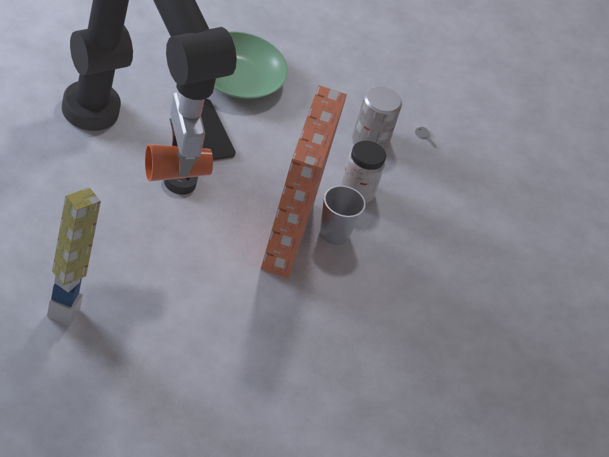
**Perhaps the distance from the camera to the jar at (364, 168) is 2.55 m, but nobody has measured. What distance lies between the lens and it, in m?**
3.94

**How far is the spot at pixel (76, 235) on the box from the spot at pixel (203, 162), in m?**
0.3

